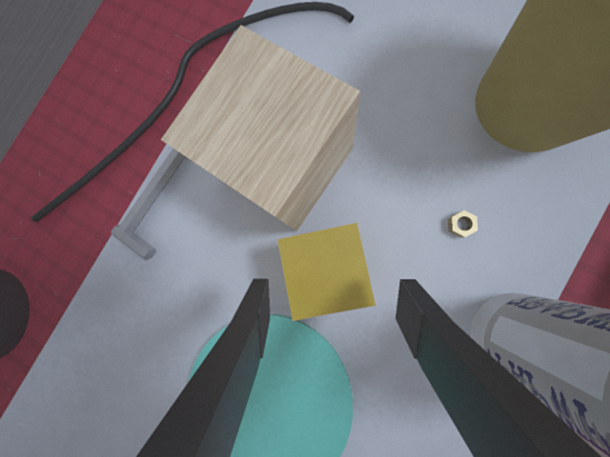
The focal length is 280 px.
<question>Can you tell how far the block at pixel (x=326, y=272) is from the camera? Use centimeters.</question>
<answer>13.1 centimetres</answer>
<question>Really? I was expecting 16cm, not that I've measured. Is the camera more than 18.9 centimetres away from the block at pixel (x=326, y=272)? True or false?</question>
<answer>false</answer>
